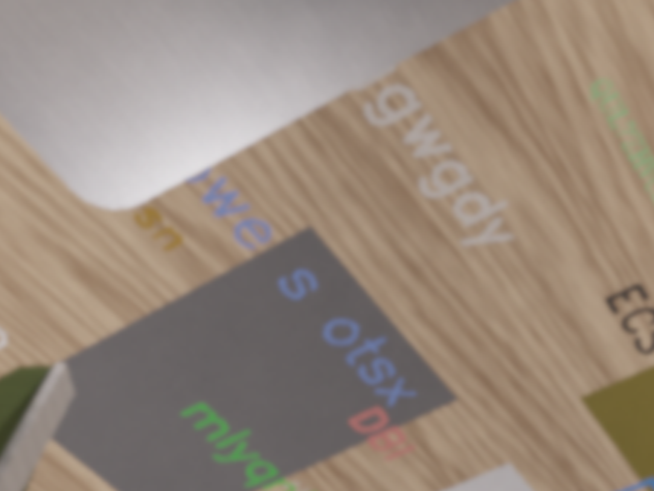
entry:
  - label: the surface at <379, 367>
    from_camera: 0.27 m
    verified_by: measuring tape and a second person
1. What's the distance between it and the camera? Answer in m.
0.27 m
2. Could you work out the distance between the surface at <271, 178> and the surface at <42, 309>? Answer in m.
0.082 m
